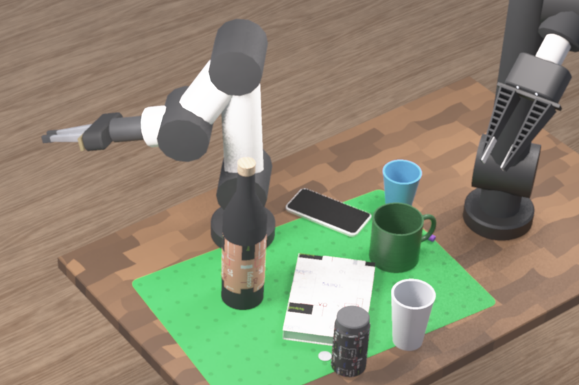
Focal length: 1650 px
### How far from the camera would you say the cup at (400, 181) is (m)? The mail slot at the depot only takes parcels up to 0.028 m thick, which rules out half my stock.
Approximately 3.11 m.

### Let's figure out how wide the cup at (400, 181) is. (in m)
About 0.06 m across.

